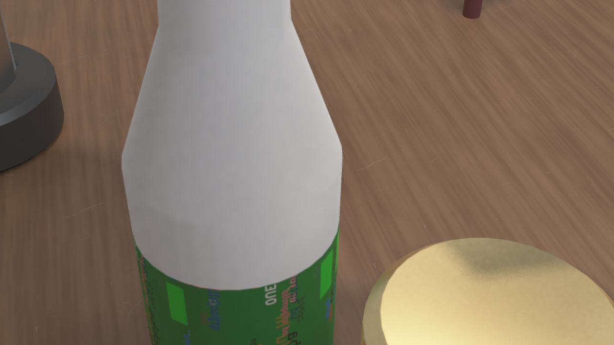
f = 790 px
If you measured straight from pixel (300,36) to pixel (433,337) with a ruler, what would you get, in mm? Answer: 389 millimeters.
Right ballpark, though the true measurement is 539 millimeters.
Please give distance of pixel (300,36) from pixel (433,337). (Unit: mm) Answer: 539 millimeters.
